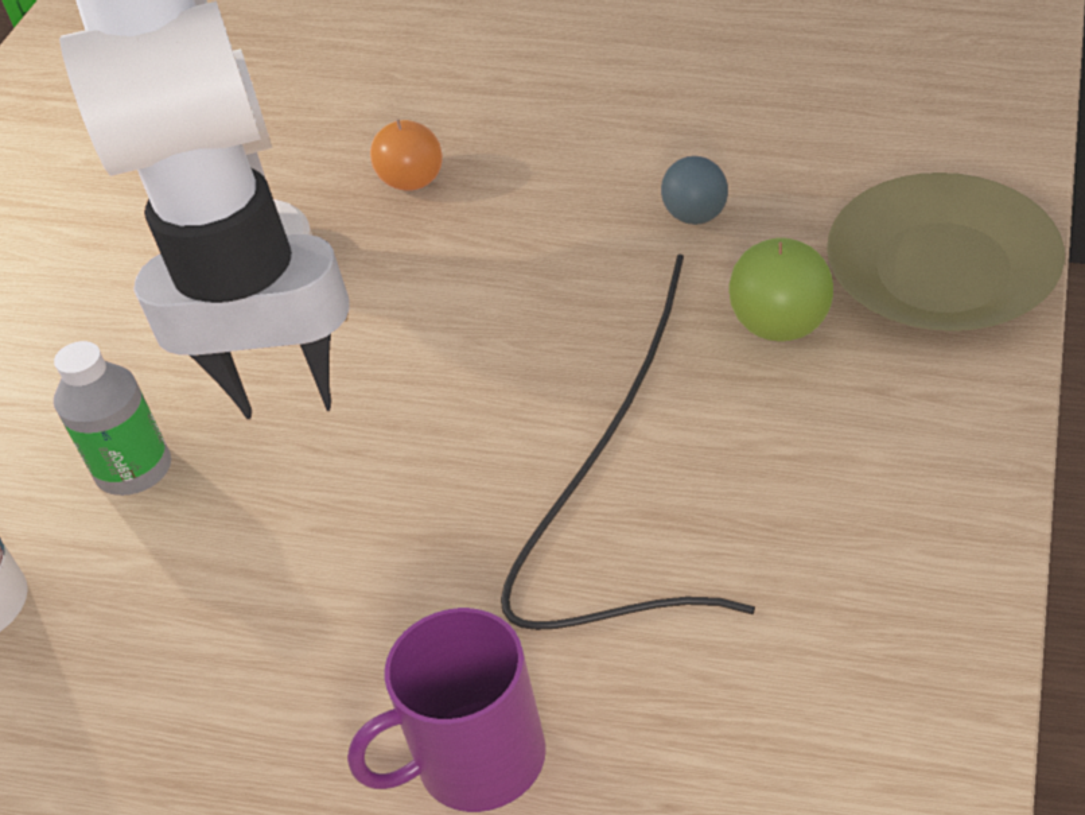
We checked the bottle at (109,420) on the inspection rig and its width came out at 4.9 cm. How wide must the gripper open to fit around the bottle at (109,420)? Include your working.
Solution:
True size ≈ 4.9 cm (your figure)
There's nothing to calculate: the width is 4.9 cm.
